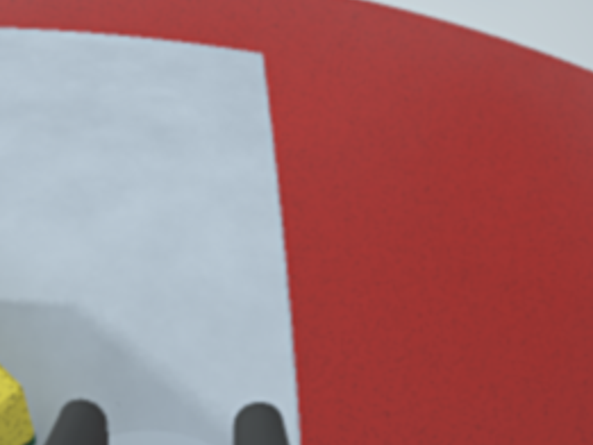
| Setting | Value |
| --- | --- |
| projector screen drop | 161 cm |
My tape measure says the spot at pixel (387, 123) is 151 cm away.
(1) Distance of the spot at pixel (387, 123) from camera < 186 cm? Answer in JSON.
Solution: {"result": true}
